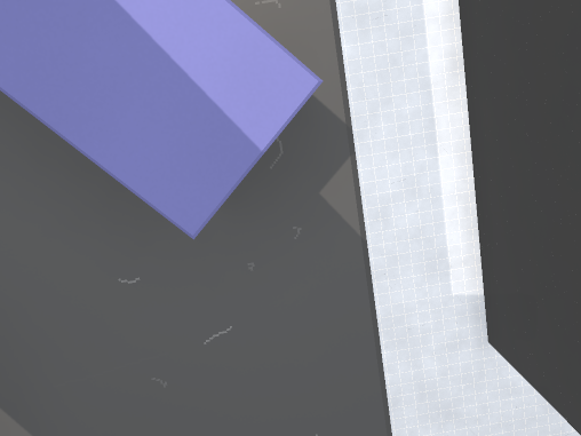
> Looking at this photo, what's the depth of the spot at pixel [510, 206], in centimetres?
91.8 centimeters
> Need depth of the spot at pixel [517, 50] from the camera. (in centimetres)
81.4 centimeters
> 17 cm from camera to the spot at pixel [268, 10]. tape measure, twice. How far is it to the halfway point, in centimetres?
8.5 centimeters
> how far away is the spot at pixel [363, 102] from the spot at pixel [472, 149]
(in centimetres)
22.3 centimeters
